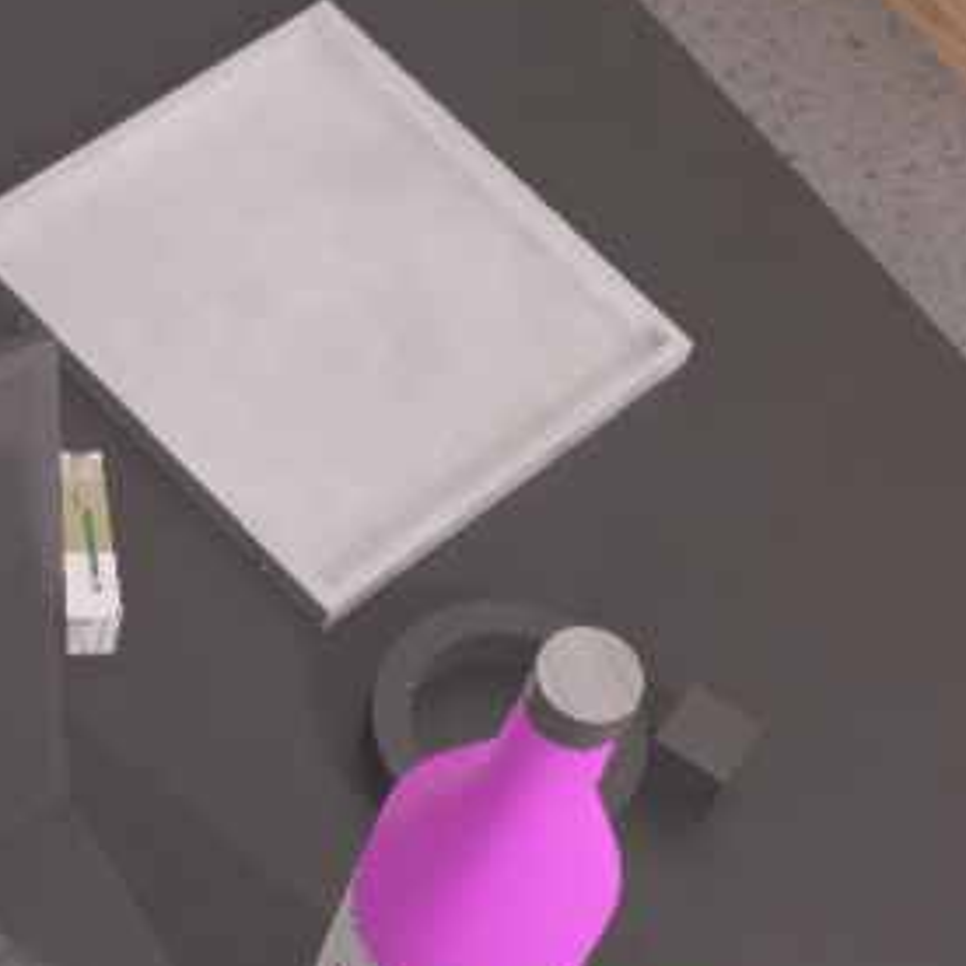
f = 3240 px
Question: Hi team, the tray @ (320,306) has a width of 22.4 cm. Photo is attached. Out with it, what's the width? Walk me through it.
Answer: True size ≈ 22.4 cm (from the question)
So the width is 22.4 cm.
